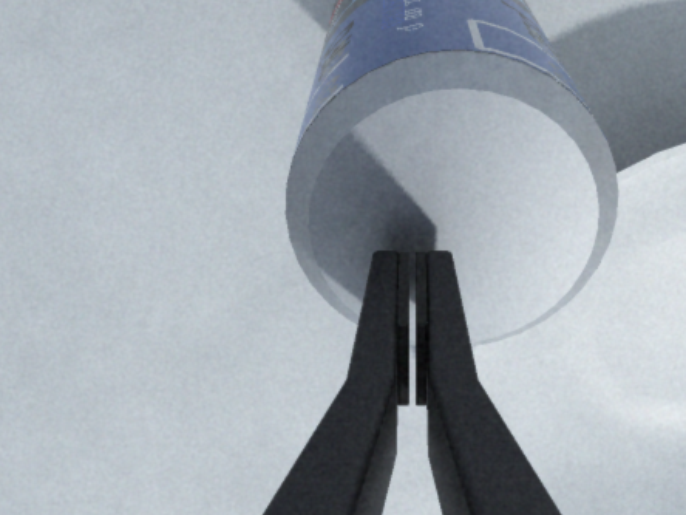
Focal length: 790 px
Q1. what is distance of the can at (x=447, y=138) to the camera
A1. 114 millimetres

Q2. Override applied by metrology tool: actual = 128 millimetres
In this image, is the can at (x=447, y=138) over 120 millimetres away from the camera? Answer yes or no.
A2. Yes

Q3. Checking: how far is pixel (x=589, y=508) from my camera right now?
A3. 339 millimetres

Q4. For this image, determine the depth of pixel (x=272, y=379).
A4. 351 millimetres

